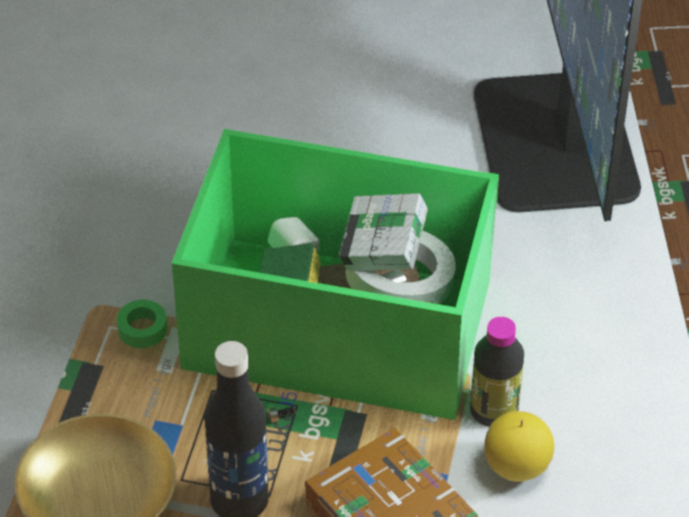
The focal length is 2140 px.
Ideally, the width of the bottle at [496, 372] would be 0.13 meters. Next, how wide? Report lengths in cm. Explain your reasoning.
Distance from the camera ≈ 219.5 cm
Edges: (473, 369), (522, 374)
Span in pixels = √((522 - 473)² + (374 - 369)²) = 49 px
True span = distance from the camera · span in pixels / focal length = 219.5 · 49 / 2140 = 5.0 cm
